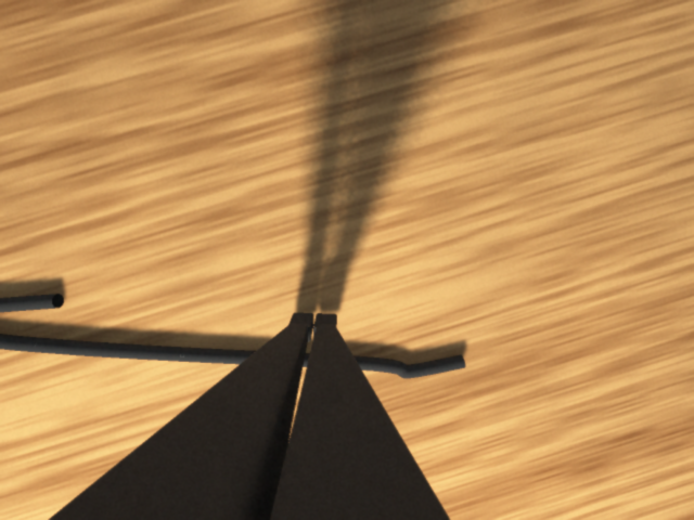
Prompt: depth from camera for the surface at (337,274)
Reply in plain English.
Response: Relative to the camera, the surface at (337,274) sits at a depth of 15.4 centimeters.

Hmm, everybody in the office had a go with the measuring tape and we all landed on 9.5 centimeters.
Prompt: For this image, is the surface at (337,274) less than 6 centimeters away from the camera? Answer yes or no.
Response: no

